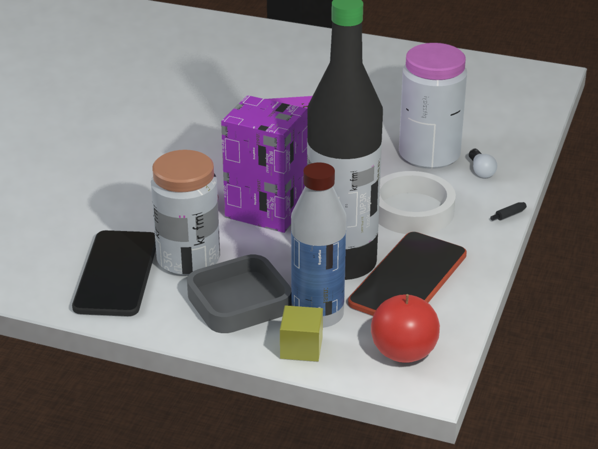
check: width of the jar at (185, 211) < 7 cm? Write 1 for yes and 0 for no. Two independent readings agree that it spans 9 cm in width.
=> 0
